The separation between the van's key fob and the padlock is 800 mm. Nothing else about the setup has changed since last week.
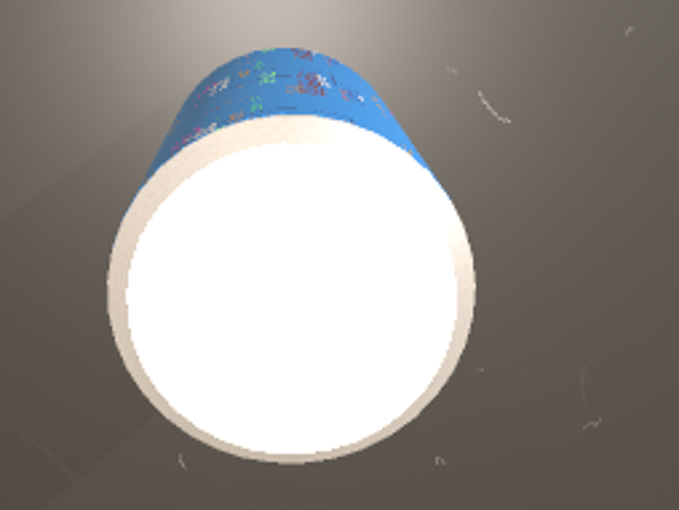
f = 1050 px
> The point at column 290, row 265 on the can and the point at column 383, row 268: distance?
16 mm
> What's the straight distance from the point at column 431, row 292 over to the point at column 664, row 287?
157 mm
